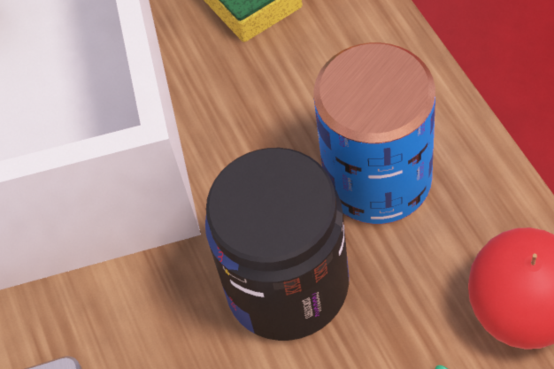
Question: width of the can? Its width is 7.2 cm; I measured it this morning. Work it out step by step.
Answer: True size = 7.2 cm (your figure)
Answer: 7.2 cm
